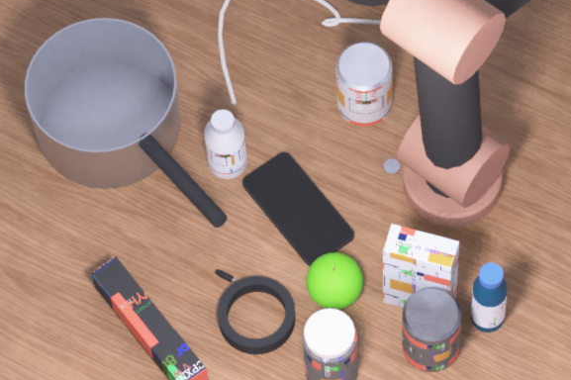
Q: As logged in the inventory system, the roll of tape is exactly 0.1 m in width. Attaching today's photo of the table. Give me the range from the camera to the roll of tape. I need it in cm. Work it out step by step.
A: True size ≈ 10.0 cm, as given
Opposite edges: (218, 315), (294, 315)
Size in the image = 294 - 218 = 76 px
Focal length ≈ 2620 px
Depth = focal length * true size / size in the image = 2620 * 10.0 / 76 = 344.7 cm
